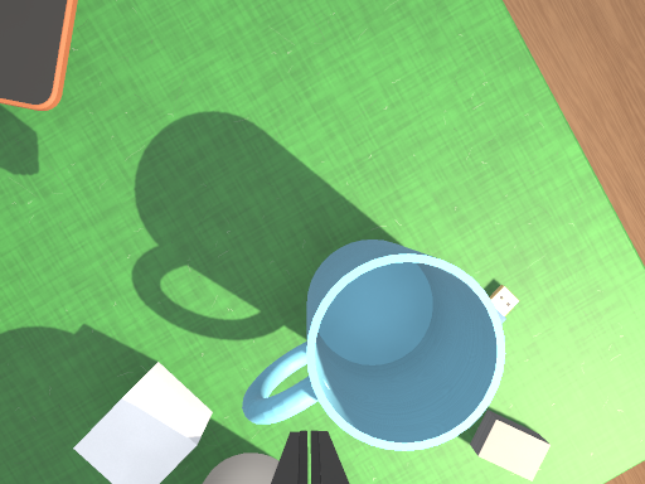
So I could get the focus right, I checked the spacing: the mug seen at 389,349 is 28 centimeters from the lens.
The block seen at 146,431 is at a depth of 24 centimeters.
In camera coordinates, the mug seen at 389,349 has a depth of 28 centimeters.
